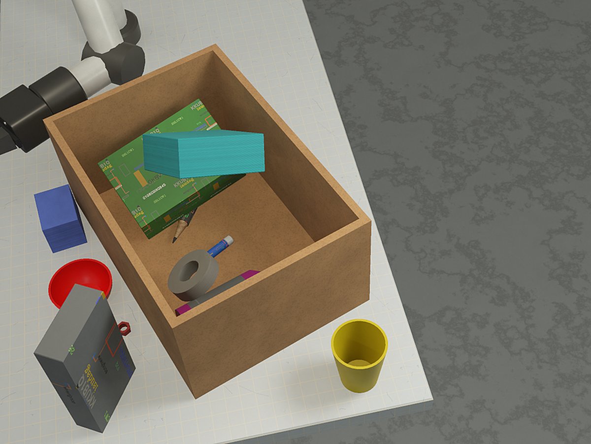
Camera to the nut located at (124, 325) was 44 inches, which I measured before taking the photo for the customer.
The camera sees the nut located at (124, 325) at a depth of 44 inches.
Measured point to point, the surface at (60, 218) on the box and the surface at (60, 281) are 3.4 inches apart.
